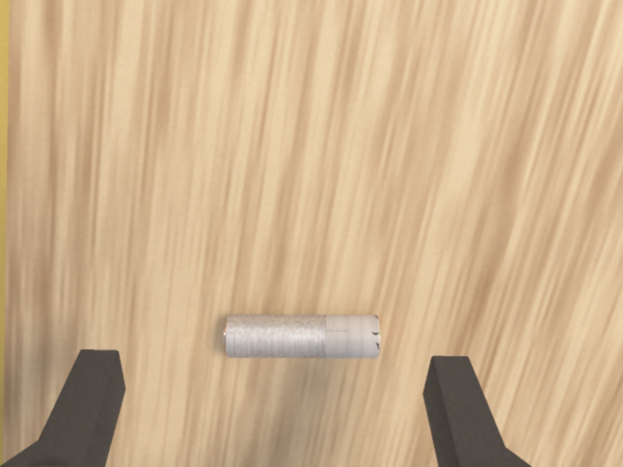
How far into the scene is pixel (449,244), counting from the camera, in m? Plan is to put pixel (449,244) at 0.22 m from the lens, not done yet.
About 0.21 m
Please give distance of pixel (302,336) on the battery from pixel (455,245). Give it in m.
About 0.06 m
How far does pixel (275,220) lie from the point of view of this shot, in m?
About 0.2 m
